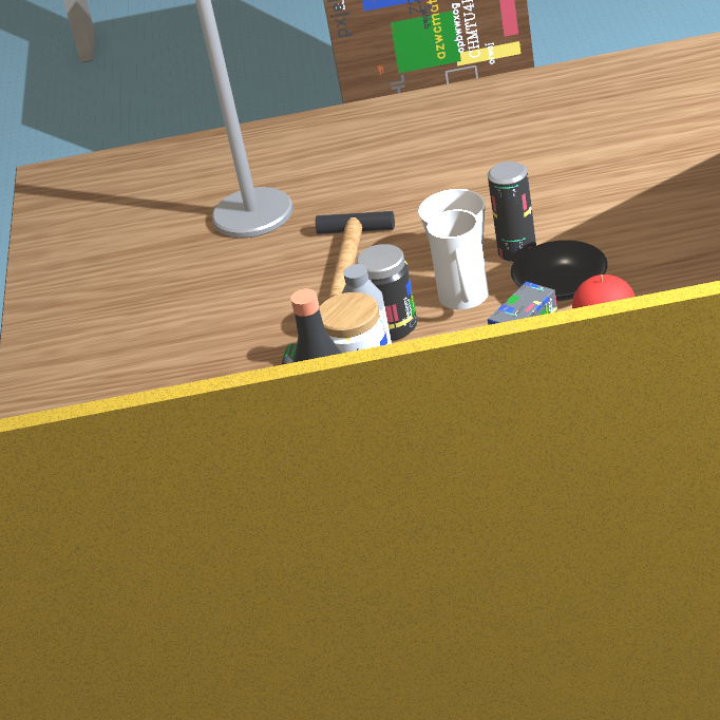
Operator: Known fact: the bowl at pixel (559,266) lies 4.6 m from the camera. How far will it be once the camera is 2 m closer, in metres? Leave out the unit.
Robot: 2.6
